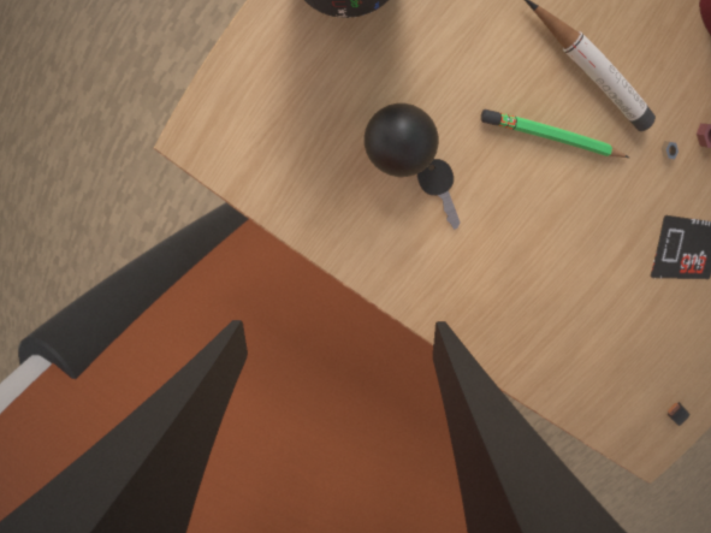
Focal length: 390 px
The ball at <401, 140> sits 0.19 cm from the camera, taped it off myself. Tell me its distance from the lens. I think there's been a mix-up: it looks like 0.192m, not 0.19 cm.
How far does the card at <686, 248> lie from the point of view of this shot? 0.248m
